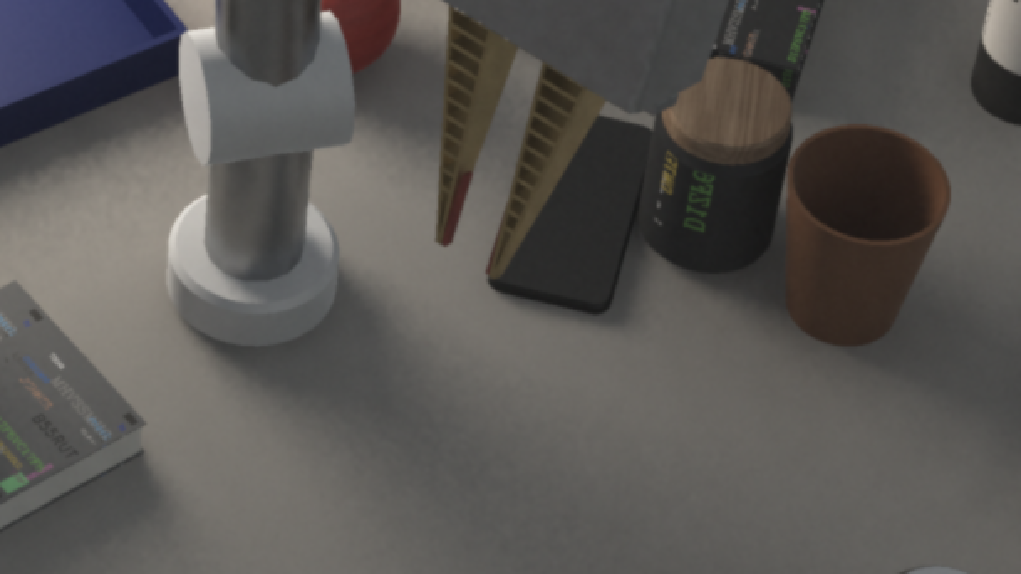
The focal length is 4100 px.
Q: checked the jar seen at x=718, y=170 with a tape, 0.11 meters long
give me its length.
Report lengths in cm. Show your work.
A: Real size ≈ 11.0 cm, as given
There's nothing to calculate: the length is 11.0 cm.
